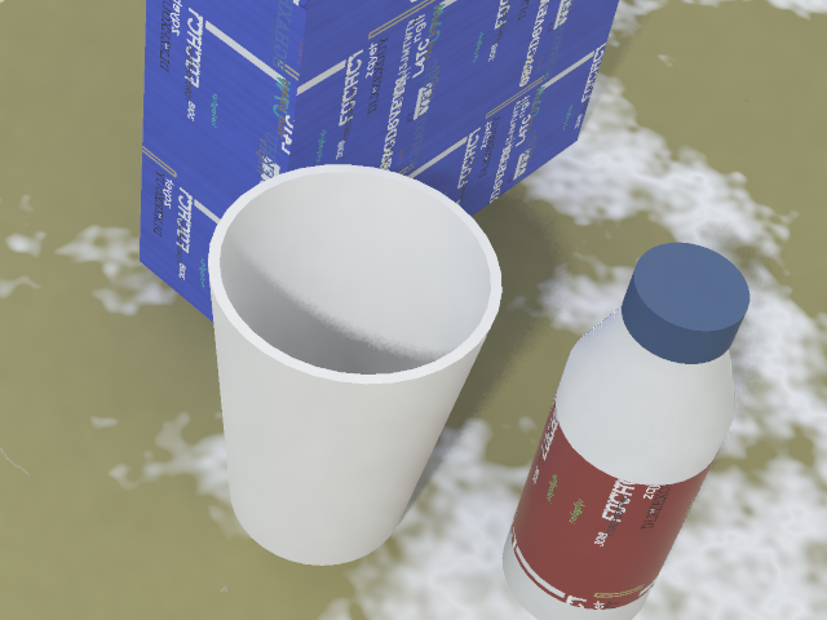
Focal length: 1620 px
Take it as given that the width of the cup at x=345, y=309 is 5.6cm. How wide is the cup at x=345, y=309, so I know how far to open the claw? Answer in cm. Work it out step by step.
Actual size ≈ 5.6 cm (your figure)
No estimate is needed, so the answer is 5.6 cm.
